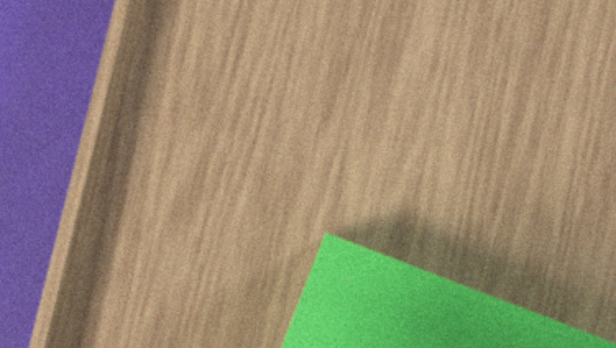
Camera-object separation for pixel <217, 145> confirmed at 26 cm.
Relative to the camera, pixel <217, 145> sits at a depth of 26 cm.
